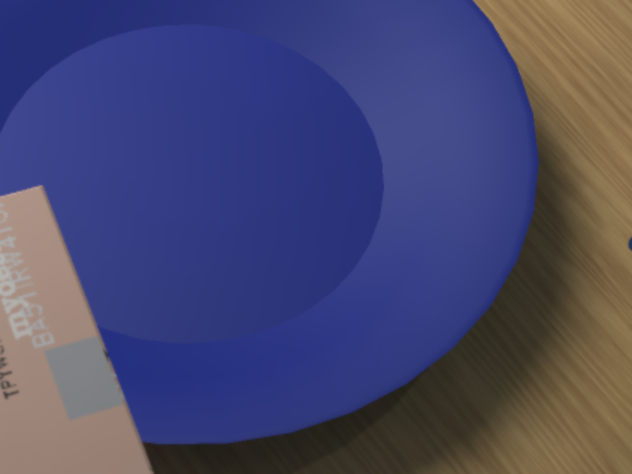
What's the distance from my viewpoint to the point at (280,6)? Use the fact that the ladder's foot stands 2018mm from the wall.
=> That's 846mm.
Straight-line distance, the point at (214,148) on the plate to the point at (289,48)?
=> My estimate is 50mm.
